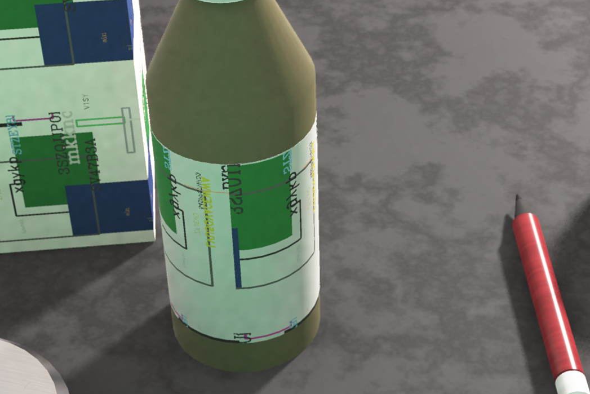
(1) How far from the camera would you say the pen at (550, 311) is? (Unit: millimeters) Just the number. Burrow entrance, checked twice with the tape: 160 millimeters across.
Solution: 504
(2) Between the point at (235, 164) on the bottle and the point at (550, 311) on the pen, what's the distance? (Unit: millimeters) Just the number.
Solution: 142
